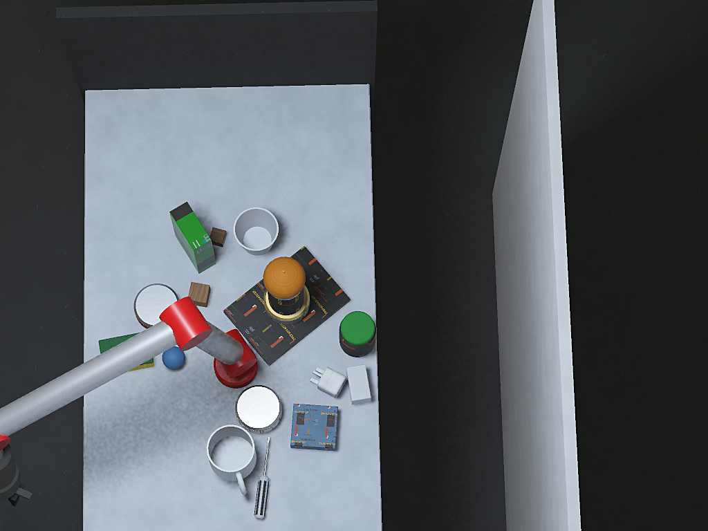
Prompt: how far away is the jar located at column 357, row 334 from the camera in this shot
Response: 4.19 m

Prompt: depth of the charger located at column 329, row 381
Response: 4.23 m

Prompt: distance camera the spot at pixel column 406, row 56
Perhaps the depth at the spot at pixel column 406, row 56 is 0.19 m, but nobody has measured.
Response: 5.3 m

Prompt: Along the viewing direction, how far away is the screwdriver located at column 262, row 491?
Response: 4.2 m

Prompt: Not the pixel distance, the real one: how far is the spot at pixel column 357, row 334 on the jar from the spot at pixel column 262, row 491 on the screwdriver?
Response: 0.33 m

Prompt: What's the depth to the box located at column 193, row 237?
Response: 4.17 m

